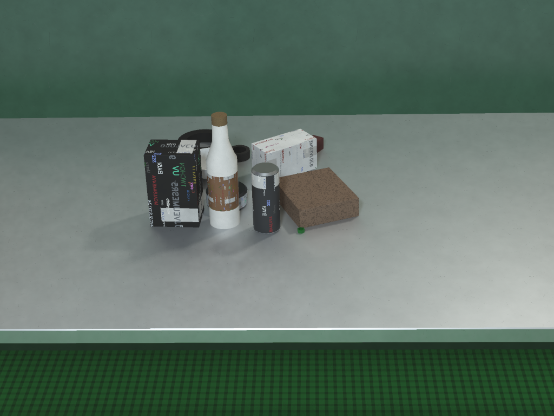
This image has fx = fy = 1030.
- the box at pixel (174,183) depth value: 1.99 m
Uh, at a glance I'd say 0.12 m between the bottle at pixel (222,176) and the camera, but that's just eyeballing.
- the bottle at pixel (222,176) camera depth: 1.97 m
